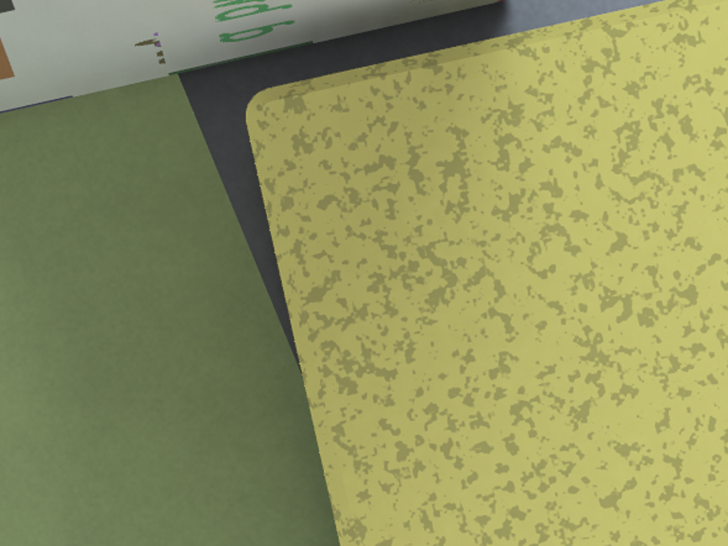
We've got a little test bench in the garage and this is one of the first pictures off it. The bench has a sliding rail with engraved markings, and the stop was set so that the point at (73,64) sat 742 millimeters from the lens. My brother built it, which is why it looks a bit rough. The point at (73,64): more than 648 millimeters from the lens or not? yes
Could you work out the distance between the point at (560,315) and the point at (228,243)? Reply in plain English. I get 39 millimeters.
